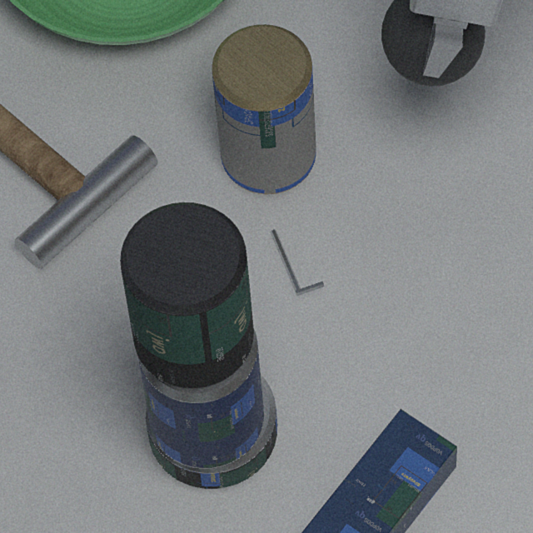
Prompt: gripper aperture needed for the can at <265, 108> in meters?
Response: 0.06

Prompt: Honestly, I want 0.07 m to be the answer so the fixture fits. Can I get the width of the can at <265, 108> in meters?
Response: 0.06

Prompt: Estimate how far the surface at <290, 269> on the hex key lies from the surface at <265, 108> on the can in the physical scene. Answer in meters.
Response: 0.13

